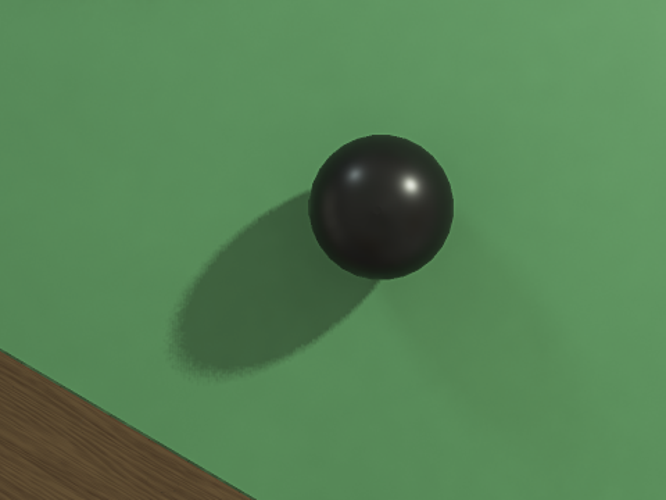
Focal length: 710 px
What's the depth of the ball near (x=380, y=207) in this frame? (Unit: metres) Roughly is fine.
around 0.19 m
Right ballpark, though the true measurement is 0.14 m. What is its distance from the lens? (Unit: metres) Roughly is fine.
0.14 m
